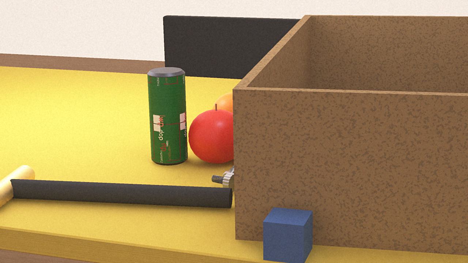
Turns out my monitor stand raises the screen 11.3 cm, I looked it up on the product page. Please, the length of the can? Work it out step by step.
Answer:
Depth ≈ 113.8 cm
Opposite edges: (165, 67), (169, 165)
Size in pixels = √((169 − 165)² + (165 − 67)²) = 98 px
Focal length ≈ 800 px
True size = depth × size in pixels / focal length = 113.8 × 98 / 800 = 13.9 cm
